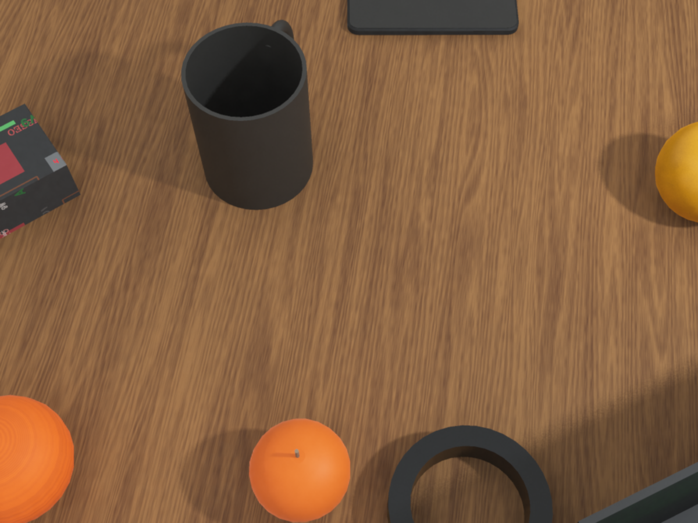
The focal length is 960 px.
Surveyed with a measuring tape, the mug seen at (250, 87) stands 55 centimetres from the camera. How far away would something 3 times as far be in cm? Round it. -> 165 centimetres
